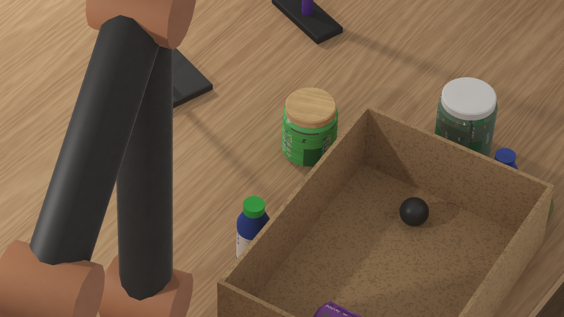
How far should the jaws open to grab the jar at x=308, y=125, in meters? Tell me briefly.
About 0.08 m across.
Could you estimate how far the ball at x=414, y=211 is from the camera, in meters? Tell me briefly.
I'd estimate 2.42 m.
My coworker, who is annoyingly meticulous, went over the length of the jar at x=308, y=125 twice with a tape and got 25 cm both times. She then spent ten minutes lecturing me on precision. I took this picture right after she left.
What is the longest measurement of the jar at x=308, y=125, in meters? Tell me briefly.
The stated value is 0.25 m.
